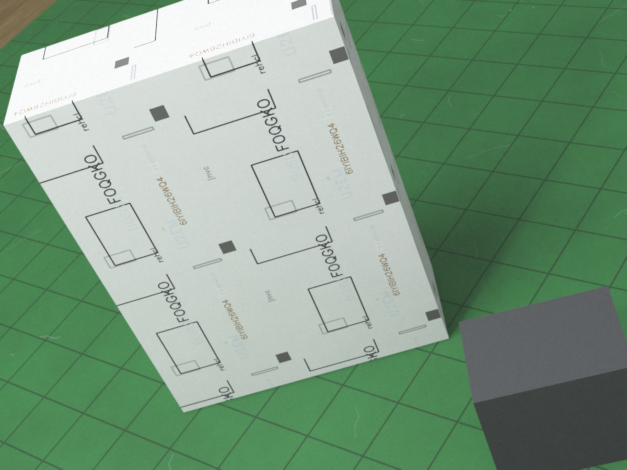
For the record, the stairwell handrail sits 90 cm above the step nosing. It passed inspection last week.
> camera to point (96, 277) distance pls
Approximately 73.5 cm.
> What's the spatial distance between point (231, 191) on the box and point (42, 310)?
Approximately 26.2 cm.
